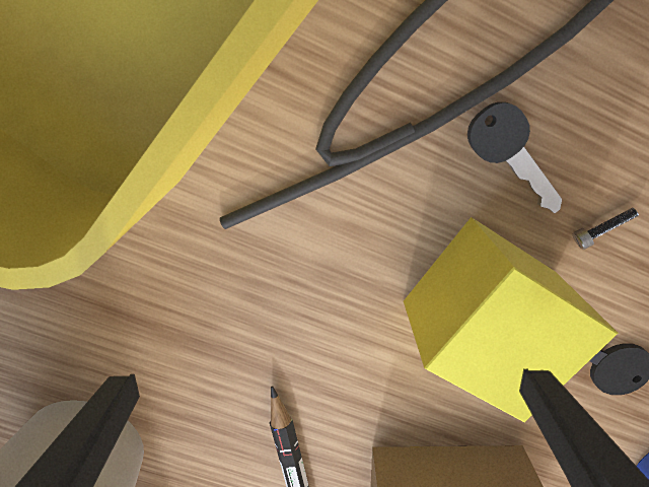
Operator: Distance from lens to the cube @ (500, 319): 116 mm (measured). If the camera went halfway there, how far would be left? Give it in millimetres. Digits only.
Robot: 58
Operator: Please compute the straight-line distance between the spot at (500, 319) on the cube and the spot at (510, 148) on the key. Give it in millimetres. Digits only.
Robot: 49
